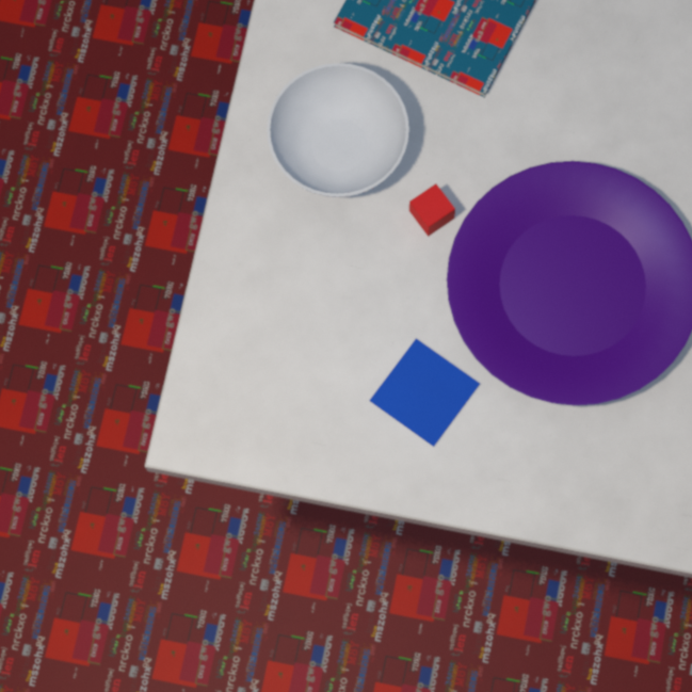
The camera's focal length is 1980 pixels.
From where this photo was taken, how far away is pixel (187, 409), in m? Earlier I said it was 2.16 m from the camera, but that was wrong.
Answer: 2.08
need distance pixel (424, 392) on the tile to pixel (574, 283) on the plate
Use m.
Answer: 0.2
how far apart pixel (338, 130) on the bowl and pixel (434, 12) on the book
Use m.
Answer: 0.17
